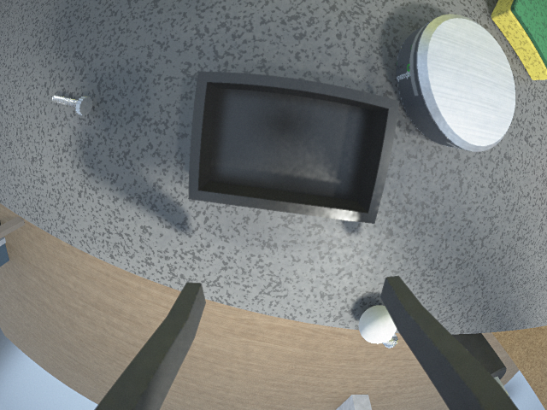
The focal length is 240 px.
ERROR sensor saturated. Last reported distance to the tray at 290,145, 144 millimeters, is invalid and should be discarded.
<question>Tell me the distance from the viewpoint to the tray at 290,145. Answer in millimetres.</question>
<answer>Seen from the camera, the tray at 290,145 lies at a depth of 141 millimeters.</answer>
